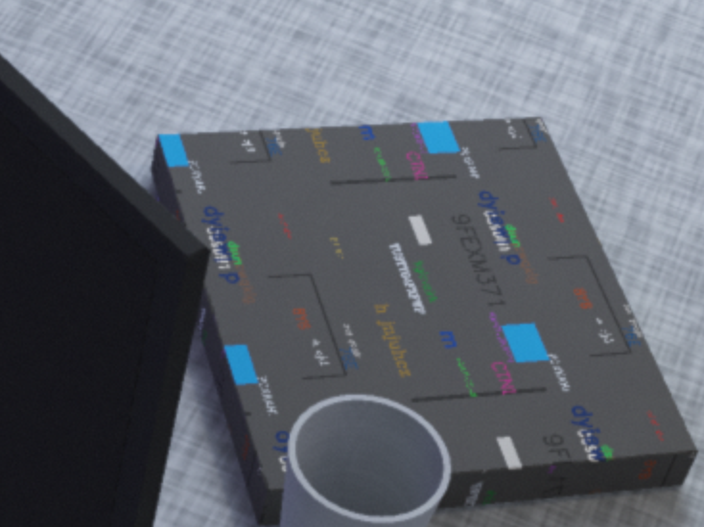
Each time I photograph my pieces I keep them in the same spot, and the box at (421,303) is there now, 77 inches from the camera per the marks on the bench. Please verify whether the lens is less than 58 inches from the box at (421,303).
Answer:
No.
